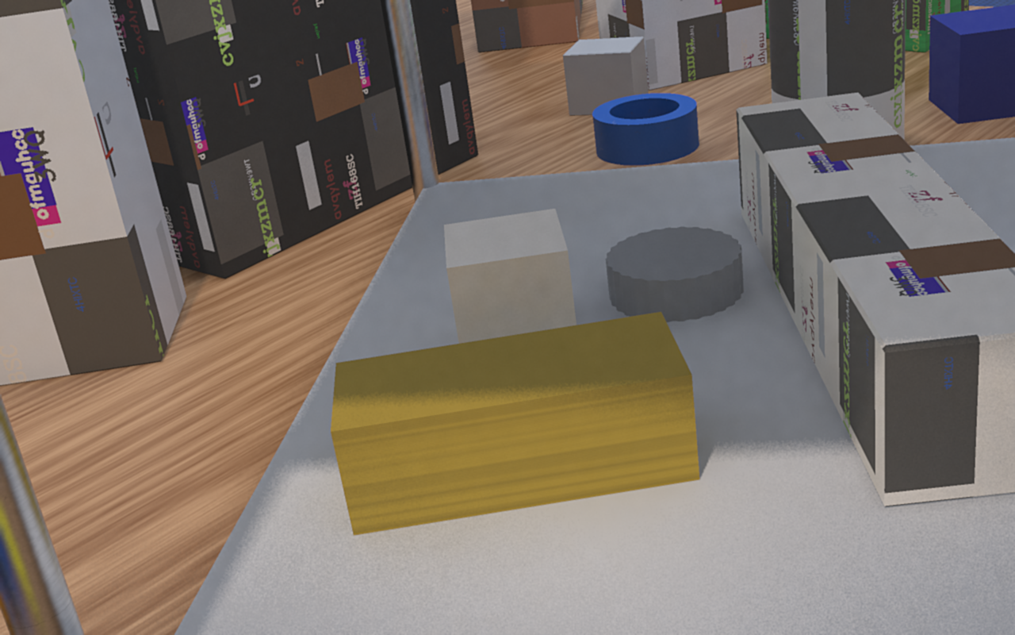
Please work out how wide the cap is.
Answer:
It measures about 41mm.
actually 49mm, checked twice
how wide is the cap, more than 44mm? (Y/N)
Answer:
Y
